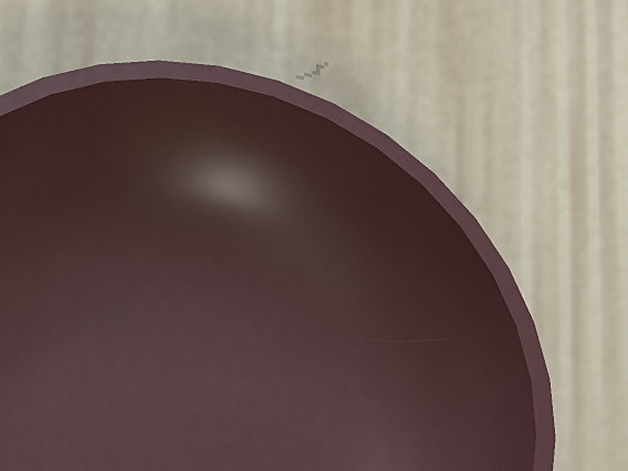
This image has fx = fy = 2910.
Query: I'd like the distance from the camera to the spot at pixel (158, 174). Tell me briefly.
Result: Roughly 44.4 centimeters.
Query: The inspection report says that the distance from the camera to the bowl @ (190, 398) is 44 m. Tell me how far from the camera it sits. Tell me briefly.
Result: That 44 m doesn't fit this picture. I'd estimate 43.5 centimeters.
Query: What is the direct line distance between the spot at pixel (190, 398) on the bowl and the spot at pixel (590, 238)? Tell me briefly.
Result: Around 7.7 centimeters, point to point.
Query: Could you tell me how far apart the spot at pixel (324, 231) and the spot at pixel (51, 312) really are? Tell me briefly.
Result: Estimated: 4.4 centimeters.
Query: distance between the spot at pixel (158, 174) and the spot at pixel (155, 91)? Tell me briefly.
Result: I'd say 1.4 centimeters.
